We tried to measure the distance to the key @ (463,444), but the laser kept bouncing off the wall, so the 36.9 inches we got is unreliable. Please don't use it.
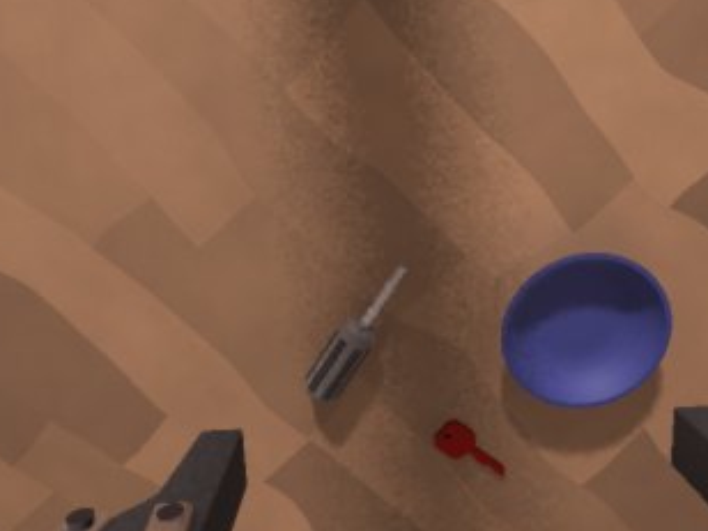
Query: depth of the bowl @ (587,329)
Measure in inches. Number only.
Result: 12.5
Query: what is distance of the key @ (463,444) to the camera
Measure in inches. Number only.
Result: 13.6
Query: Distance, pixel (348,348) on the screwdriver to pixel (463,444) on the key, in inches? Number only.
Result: 3.7
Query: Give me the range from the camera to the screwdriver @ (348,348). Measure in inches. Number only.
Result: 12.2
